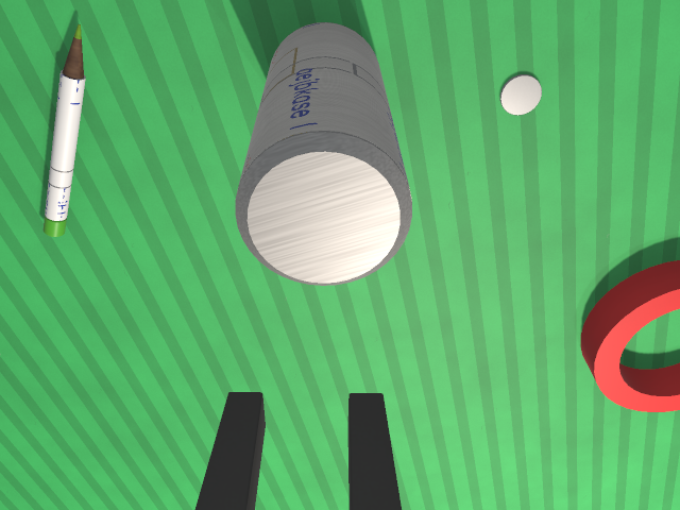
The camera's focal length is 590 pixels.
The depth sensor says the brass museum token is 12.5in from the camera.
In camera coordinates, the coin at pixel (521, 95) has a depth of 11.4in.
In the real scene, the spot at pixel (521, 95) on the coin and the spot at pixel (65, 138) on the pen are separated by 8.8in, point to point.
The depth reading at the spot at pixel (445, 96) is 11.4in.
